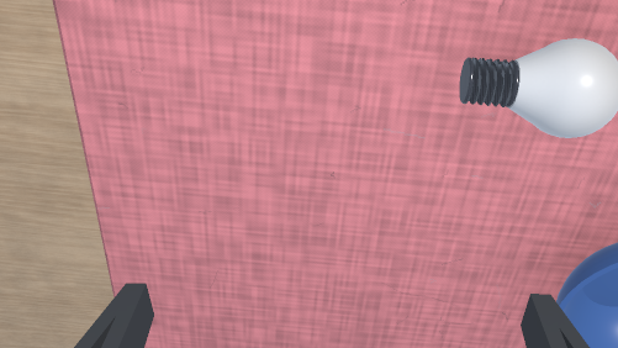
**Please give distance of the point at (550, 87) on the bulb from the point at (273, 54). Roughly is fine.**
10 cm

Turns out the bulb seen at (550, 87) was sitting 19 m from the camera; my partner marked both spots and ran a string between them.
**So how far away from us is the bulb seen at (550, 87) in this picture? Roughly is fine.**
I think there's been a mix-up: it looks like 19 cm, not 19 m.

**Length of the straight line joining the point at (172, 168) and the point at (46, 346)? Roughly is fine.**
131 cm

